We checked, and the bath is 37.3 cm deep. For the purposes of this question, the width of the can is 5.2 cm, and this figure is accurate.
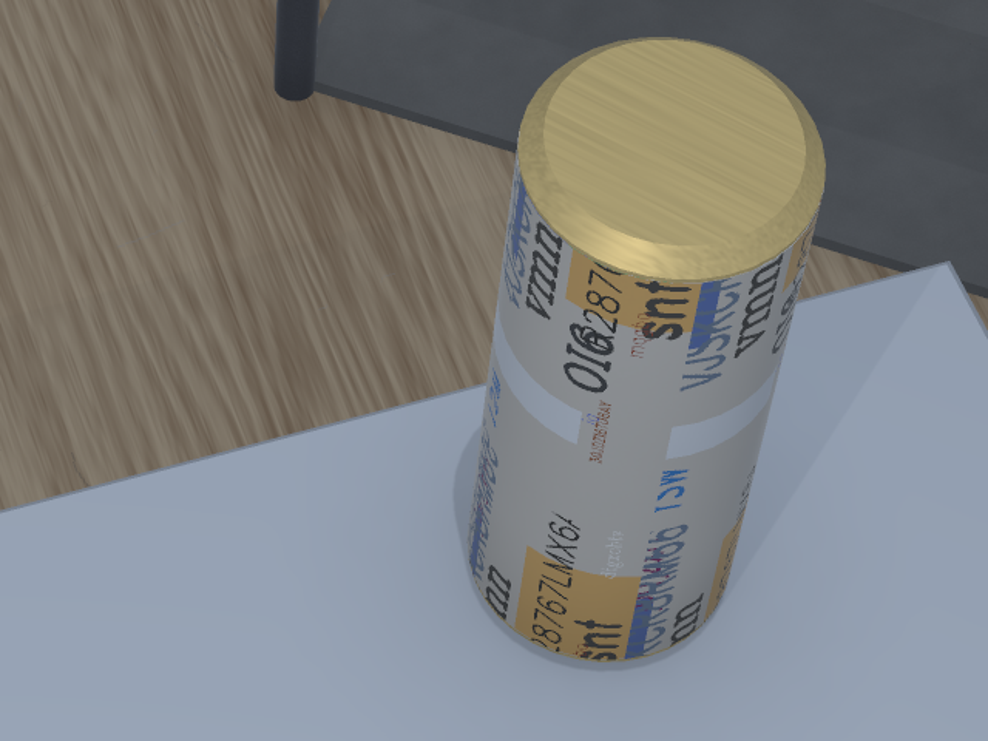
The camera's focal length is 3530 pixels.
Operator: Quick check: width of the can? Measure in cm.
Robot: 5.2 cm
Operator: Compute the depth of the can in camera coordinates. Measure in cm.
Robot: Approx. 60.9 cm
